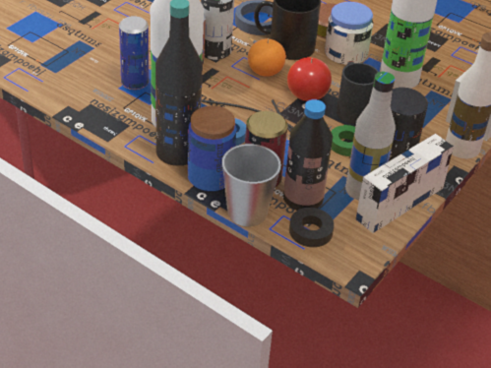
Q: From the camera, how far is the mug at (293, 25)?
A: ~1.79 m.
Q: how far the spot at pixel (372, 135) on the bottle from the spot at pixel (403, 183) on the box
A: ~0.09 m.
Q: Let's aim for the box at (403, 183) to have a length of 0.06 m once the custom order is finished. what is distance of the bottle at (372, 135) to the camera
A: ~1.45 m.
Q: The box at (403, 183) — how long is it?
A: ~0.18 m.
